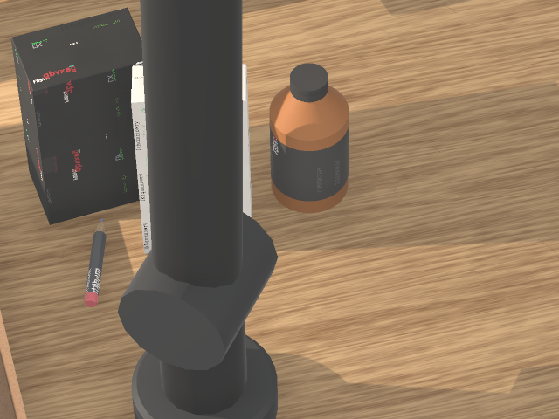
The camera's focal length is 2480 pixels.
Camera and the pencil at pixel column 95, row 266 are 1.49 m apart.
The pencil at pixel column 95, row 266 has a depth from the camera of 1.49 m.
